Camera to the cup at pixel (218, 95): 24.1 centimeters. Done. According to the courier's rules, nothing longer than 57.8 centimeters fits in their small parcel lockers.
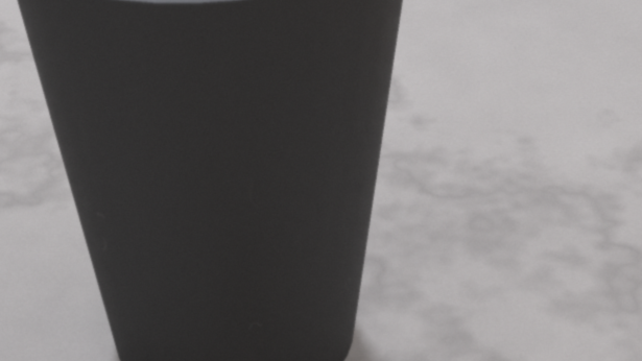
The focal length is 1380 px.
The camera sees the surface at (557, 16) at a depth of 44.6 centimeters.
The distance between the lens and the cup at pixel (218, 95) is 24.1 centimeters.
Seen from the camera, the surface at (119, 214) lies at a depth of 26.6 centimeters.
